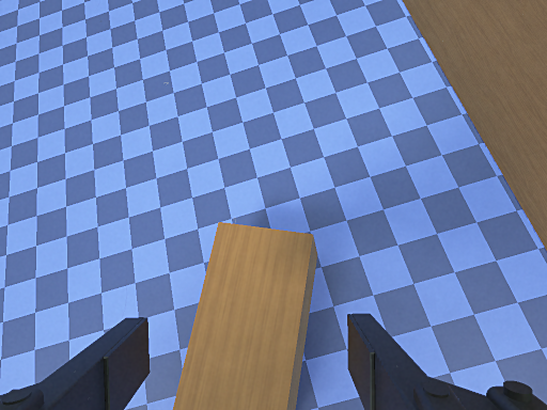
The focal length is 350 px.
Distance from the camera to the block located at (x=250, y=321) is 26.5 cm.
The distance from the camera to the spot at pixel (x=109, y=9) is 53.2 cm.
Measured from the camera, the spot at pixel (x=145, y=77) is 47 cm away.
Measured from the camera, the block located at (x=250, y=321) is 26.5 cm away.
